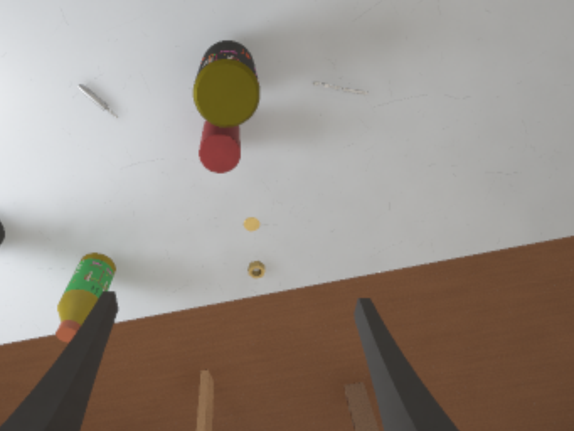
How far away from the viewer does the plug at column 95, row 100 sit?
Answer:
46.6 cm
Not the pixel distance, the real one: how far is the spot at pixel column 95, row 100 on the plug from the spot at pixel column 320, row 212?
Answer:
35.2 cm
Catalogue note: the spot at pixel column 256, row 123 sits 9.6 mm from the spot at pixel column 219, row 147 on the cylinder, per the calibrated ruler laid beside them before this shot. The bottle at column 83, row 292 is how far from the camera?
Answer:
52.3 cm
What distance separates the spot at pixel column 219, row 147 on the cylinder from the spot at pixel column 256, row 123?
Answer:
I think there's been a mix-up: it looks like 9.6 cm, not 9.6 mm.
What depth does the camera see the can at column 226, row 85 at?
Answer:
37.1 cm
